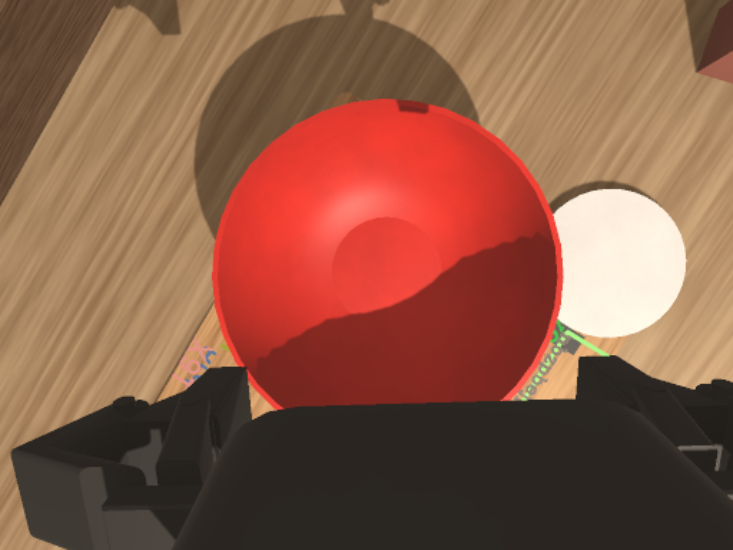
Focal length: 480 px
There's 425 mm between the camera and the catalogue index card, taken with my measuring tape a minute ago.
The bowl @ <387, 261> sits 311 mm from the camera.
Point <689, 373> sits 309 mm from the camera.
